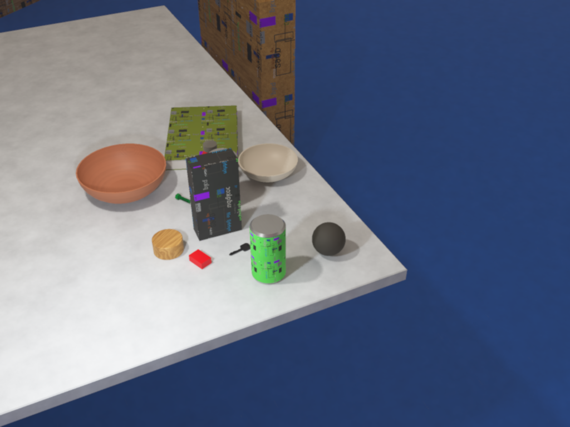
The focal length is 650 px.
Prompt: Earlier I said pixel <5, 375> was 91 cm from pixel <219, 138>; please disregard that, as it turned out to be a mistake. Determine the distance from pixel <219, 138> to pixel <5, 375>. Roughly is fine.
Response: 75 cm

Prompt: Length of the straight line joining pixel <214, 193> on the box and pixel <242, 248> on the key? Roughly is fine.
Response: 13 cm

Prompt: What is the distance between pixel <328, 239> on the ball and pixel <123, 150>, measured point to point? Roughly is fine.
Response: 56 cm

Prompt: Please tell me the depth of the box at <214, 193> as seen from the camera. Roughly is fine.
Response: 128 cm

